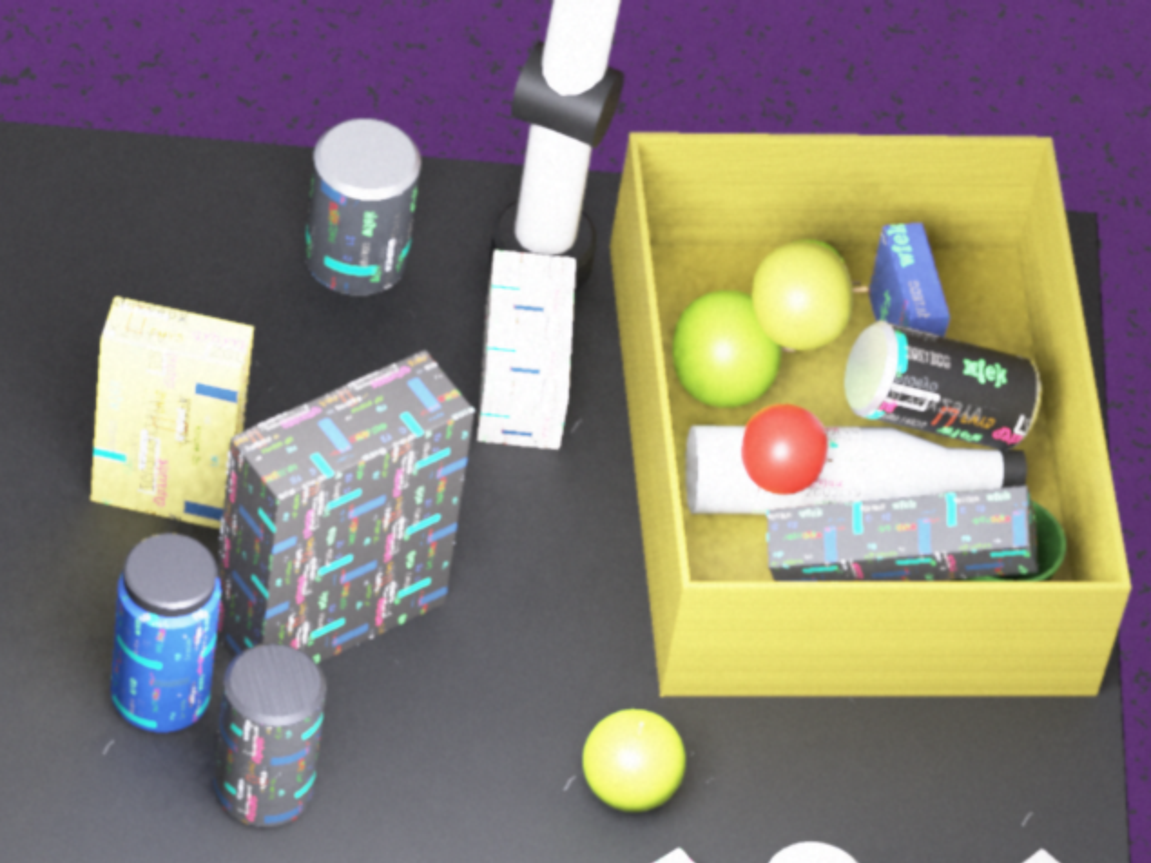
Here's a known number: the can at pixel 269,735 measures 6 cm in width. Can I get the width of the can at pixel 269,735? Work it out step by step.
Physical size = 6.0 cm (as stated)
No estimate is needed, so the answer is 6.0 cm.
